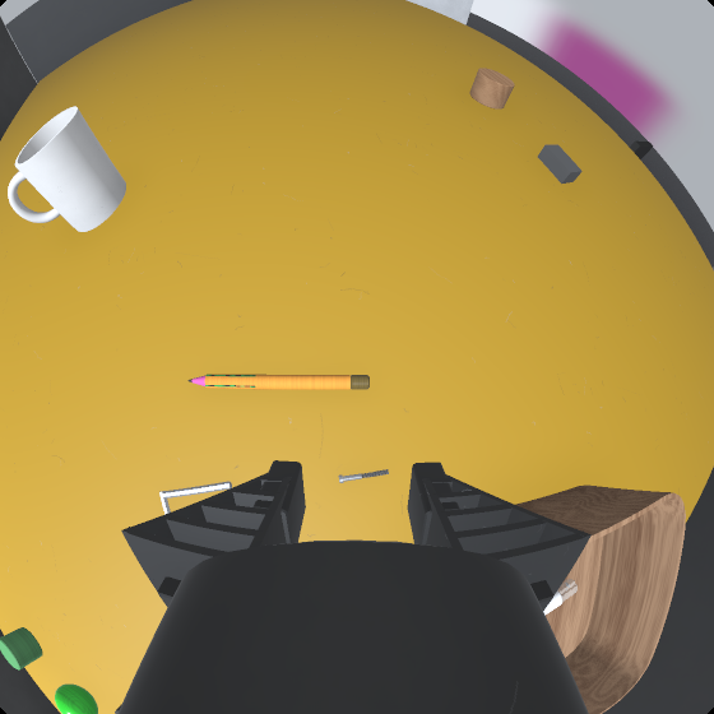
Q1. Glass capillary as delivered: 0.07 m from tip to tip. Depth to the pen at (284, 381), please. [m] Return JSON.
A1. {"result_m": 0.16}

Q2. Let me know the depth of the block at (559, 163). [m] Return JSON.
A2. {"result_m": 0.22}

